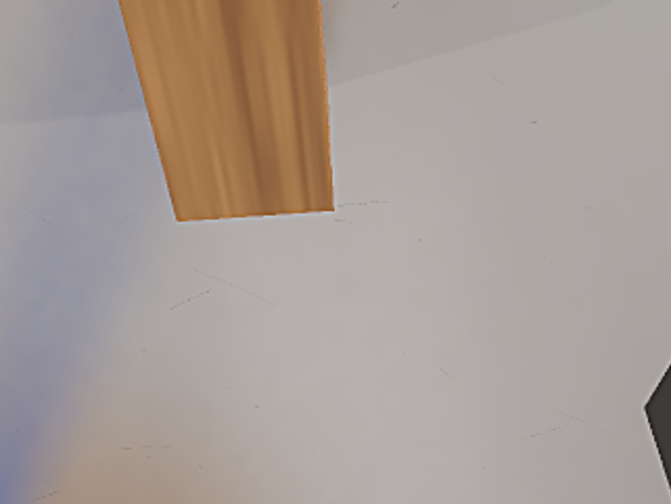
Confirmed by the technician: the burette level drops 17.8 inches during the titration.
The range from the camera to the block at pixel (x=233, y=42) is 6.3 inches.
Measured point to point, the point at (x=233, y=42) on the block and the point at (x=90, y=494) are 11.6 inches apart.
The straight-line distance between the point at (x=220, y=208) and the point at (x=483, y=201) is 4.1 inches.
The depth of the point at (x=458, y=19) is 8.5 inches.
